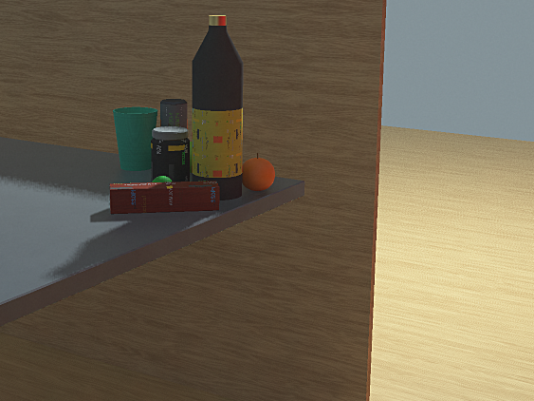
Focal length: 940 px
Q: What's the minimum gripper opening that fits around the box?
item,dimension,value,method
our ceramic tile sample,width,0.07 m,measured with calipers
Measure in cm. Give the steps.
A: Distance ~ 152.6 cm
Opposite edges: (163, 183), (164, 211)
Span in pixels = sqrt((164 - 163)**2 + (211 - 183)**2) = 28 px
True span = distance * span in pixels / focal length = 152.6 * 28 / 940 = 4.5 cm
